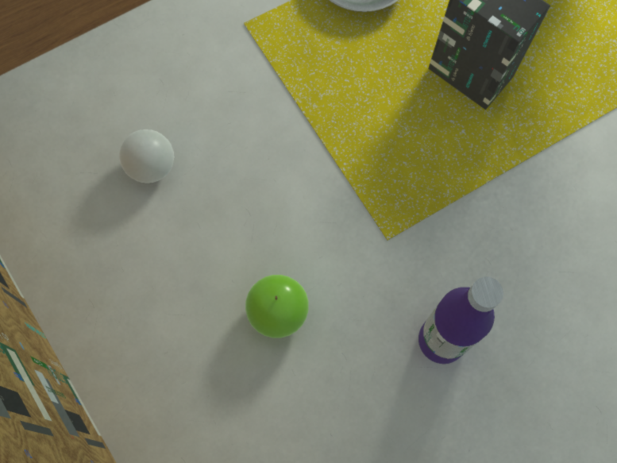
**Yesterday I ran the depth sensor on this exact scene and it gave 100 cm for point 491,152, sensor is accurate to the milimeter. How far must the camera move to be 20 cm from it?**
80 cm

